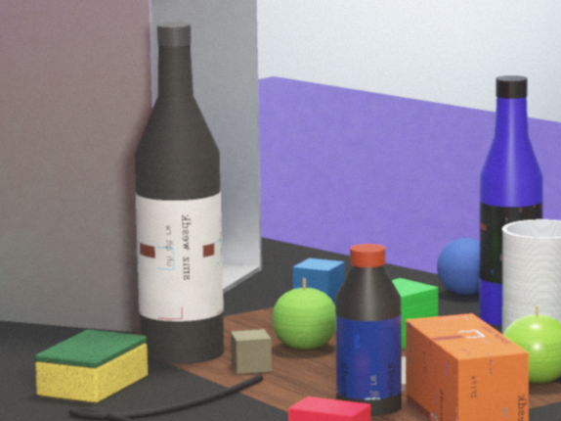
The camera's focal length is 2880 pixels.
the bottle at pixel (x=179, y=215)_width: 0.07 m
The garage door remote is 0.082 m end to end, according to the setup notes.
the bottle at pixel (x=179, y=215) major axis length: 0.31 m
